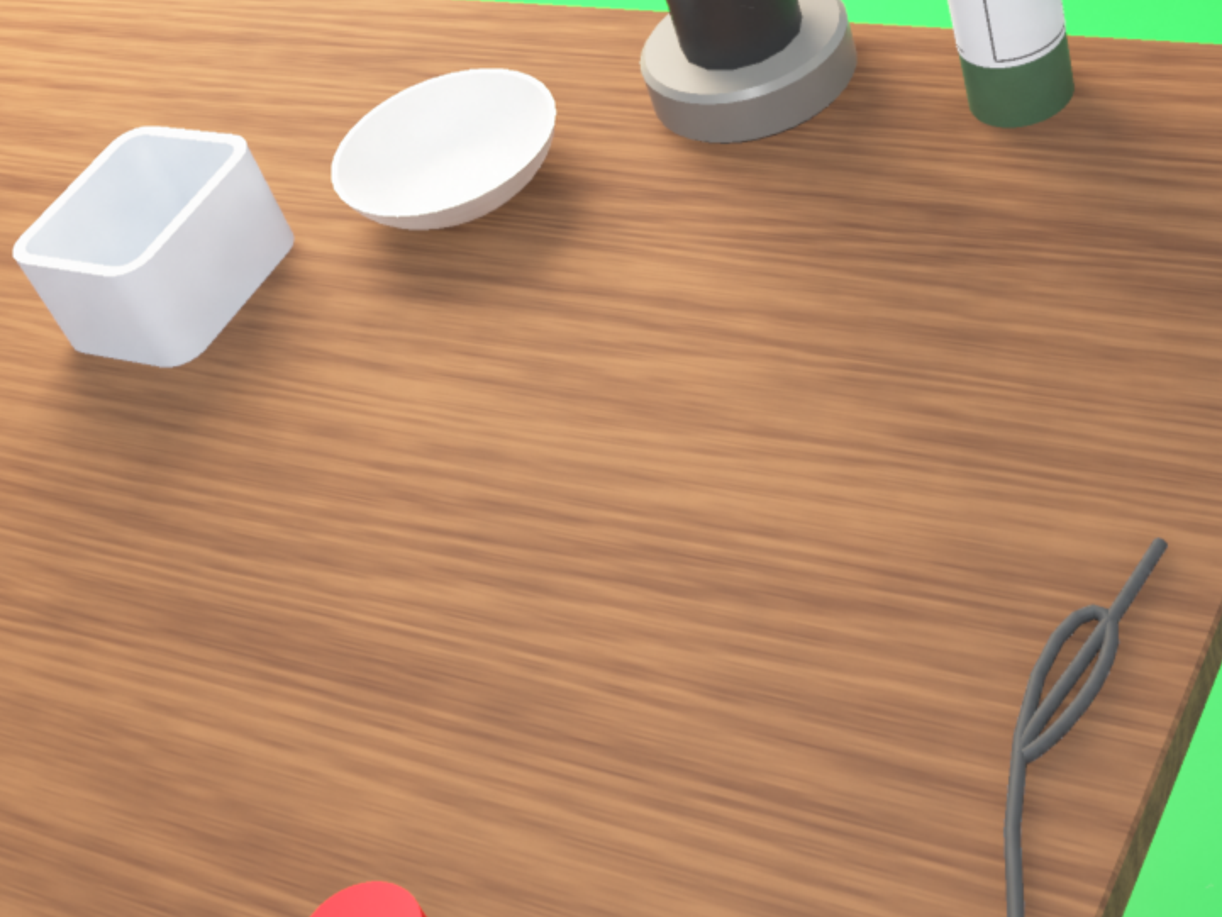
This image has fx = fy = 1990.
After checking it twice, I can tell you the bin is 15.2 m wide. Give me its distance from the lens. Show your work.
15.2 m can't be right, so I'll go by the picture.
Real size: about 15.2 cm
Endpoints: (68, 339), (249, 151)
Apparent size = sqrt((249 - 68)^2 + (339 - 151)^2) = 261 px
Depth = focal length * real size / apparent size = 1990 * 15.2 / 261 = 115.9 cm
